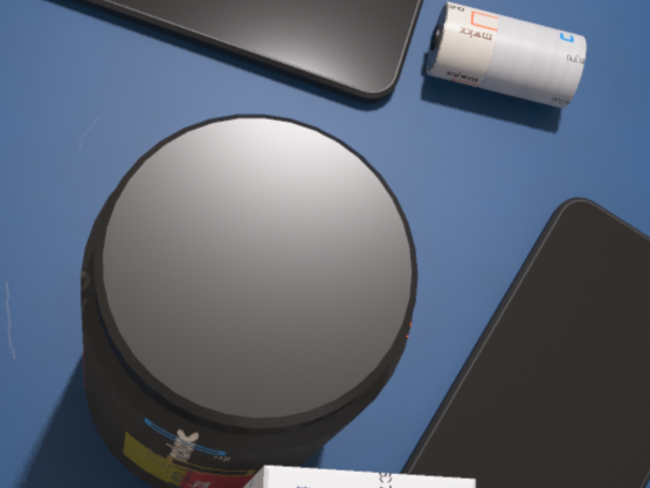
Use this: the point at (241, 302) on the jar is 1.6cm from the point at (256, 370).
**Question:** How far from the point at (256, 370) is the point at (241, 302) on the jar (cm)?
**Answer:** A straight line from the point at (241, 302) on the jar to the point at (256, 370) would be 1.6cm long.

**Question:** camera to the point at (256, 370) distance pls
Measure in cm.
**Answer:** The camera is separated from the point at (256, 370) by 29.8cm.

